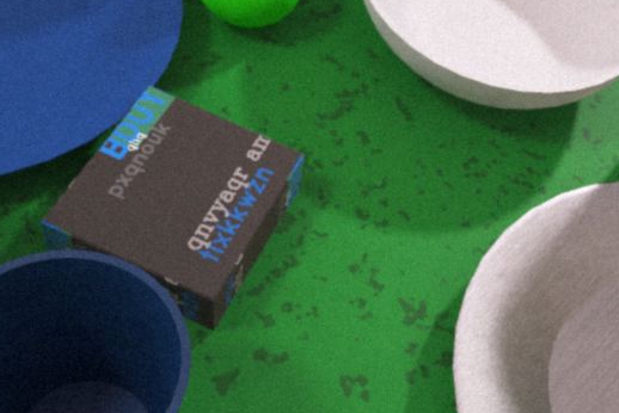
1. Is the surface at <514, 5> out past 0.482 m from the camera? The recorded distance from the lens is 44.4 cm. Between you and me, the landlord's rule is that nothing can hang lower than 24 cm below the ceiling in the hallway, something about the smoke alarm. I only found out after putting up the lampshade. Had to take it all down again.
no
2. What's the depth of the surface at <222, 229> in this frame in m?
0.336 m
